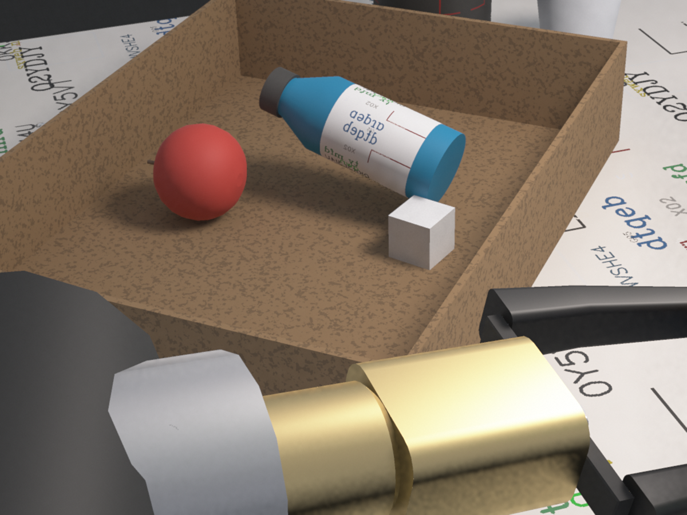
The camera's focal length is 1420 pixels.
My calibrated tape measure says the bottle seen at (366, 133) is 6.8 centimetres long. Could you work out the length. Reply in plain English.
The stated value is 6.8 centimetres.
